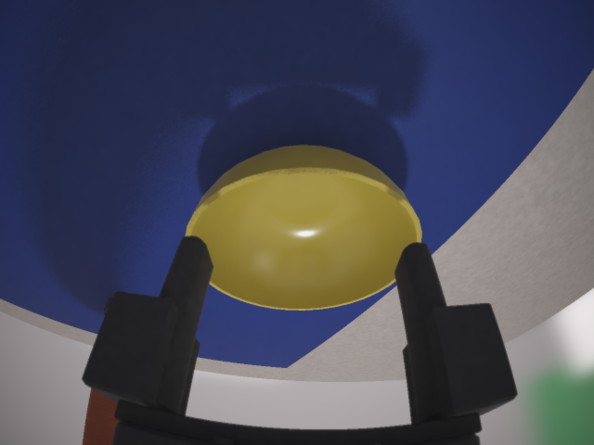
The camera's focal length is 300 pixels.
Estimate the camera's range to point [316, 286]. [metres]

0.23

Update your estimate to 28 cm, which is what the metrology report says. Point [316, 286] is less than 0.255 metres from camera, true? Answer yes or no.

No.

